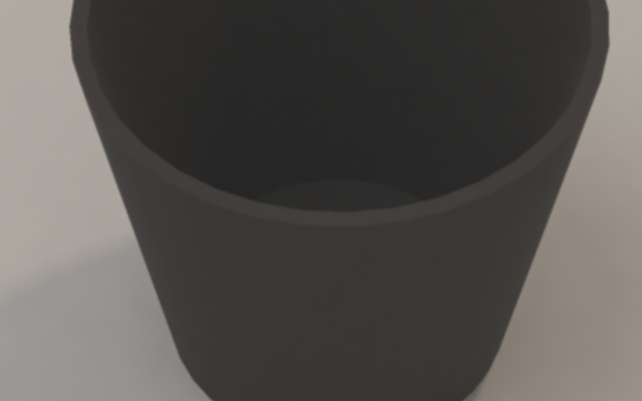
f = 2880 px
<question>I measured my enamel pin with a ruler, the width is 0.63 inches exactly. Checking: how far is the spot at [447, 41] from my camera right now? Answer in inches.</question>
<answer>20.8</answer>
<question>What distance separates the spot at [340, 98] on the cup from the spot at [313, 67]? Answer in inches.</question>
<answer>0.4</answer>
